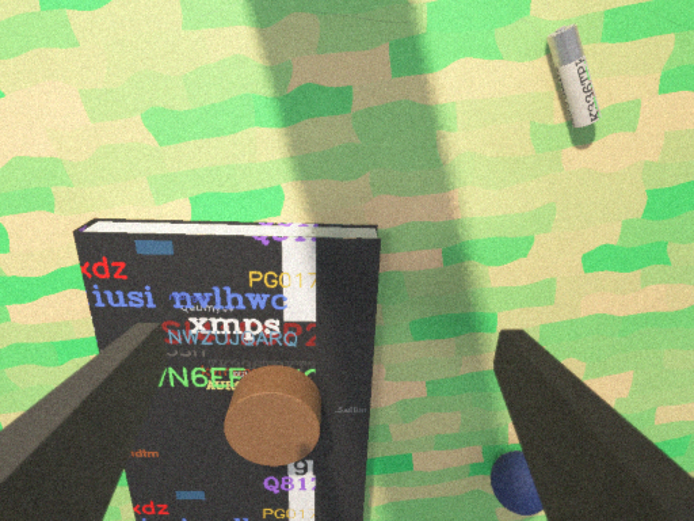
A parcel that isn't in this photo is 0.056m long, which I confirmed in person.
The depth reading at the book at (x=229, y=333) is 0.273m.
